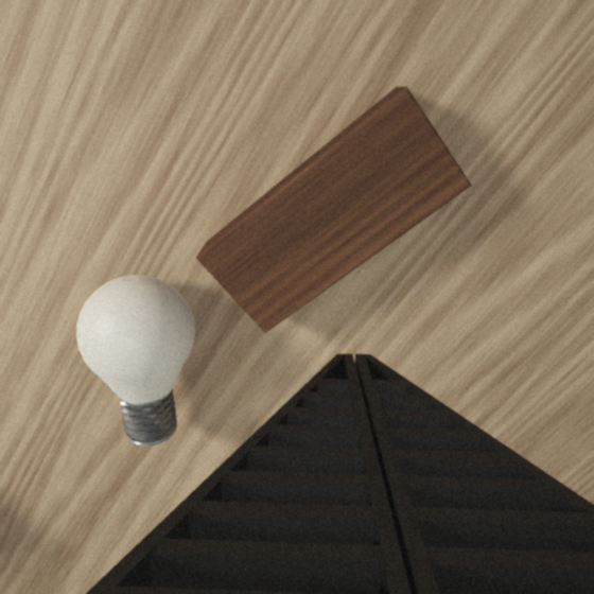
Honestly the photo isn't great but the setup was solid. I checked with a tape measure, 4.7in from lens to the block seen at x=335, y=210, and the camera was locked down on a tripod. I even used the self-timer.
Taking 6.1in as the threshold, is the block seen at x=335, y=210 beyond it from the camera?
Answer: no
